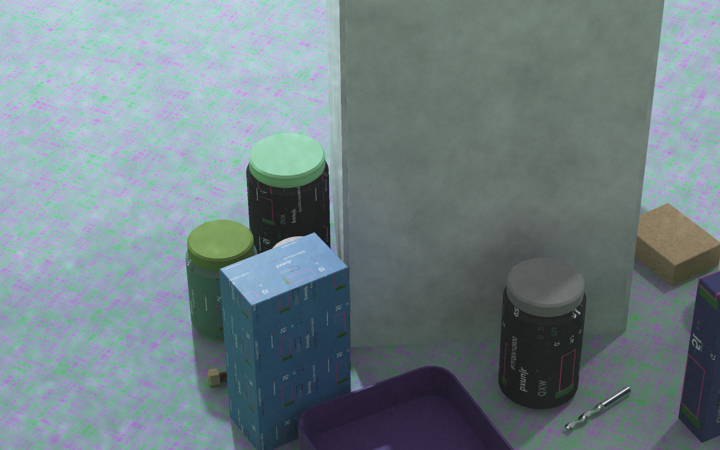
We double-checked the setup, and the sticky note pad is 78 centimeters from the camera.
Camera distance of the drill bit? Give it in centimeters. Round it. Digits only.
159

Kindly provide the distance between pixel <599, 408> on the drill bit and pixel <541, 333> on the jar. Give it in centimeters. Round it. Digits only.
11

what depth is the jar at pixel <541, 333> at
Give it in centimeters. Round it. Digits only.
154

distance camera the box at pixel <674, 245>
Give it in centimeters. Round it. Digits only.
174

